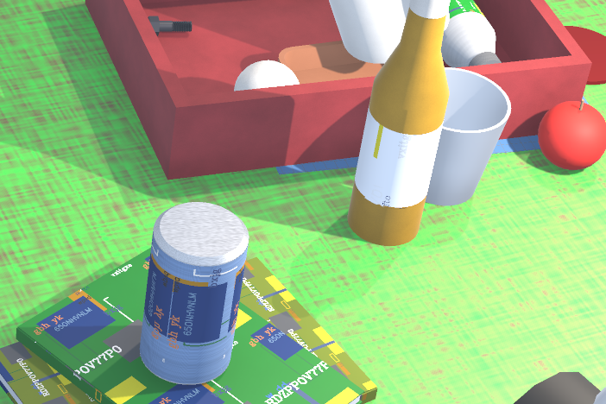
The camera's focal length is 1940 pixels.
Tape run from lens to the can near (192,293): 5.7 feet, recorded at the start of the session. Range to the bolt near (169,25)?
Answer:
7.5 feet
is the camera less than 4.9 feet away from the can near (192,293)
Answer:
No
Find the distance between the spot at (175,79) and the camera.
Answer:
6.8 feet
